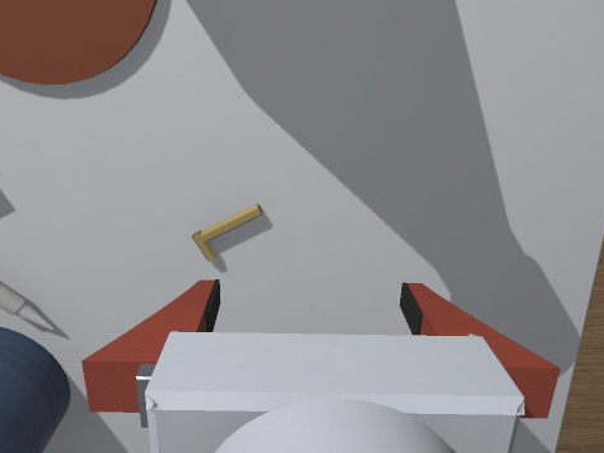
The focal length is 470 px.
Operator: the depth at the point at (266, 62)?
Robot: approx. 0.195 metres
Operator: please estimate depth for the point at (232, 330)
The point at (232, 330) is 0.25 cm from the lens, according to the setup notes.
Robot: 0.25 cm can't be right. It looks like about 0.247 metres.
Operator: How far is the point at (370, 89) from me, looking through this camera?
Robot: approx. 0.2 metres
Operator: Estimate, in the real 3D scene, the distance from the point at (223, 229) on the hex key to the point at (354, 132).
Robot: approx. 0.074 metres
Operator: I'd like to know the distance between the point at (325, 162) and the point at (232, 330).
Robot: approx. 0.102 metres
